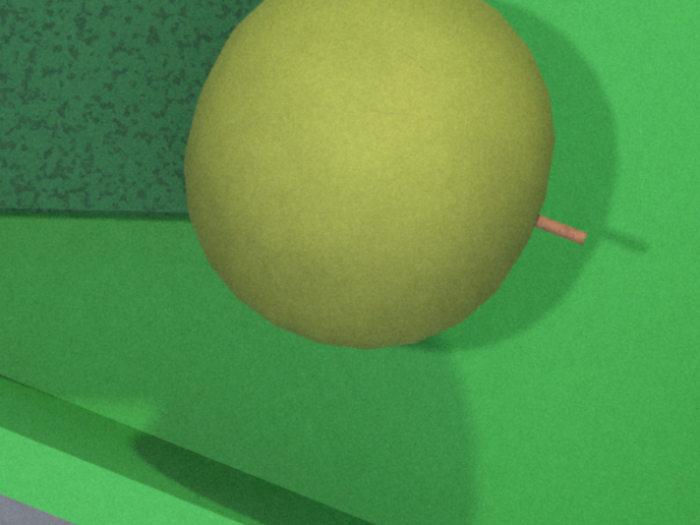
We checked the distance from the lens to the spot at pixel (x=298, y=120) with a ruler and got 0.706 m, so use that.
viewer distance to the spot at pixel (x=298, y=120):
0.706 m
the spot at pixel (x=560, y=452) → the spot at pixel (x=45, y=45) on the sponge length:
0.189 m
